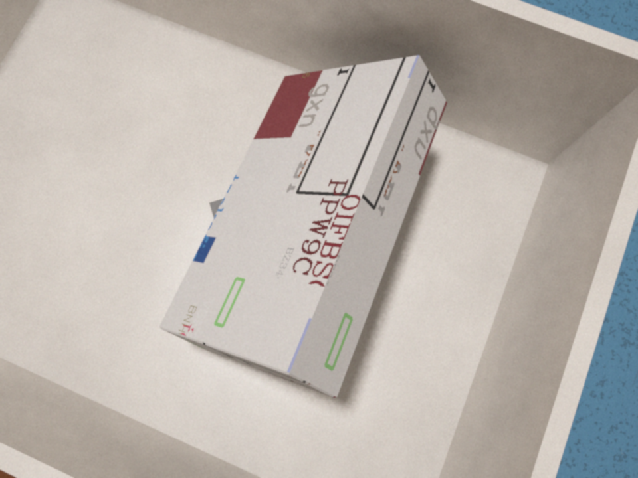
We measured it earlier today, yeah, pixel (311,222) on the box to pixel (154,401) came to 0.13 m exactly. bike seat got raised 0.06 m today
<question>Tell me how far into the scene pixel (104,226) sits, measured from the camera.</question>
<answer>0.282 m</answer>
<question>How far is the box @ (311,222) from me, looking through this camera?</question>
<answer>0.204 m</answer>
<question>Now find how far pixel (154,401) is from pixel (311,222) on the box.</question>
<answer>0.13 m</answer>
